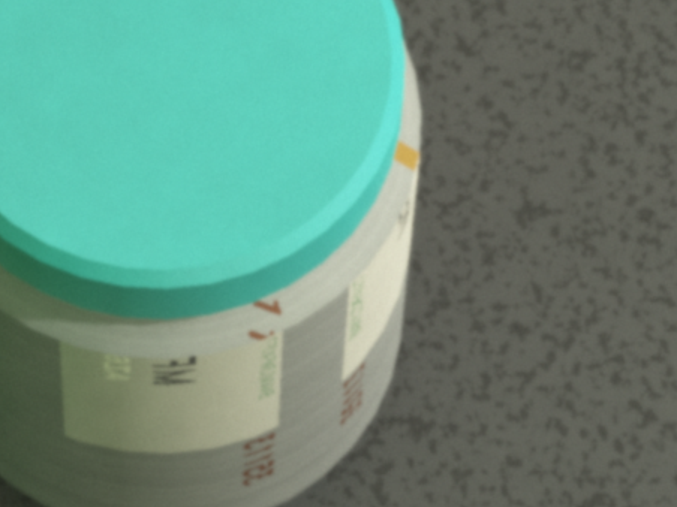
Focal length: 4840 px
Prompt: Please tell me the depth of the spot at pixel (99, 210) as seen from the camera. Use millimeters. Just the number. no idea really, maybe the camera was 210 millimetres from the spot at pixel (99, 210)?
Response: 685

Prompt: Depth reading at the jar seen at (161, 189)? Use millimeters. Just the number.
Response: 687

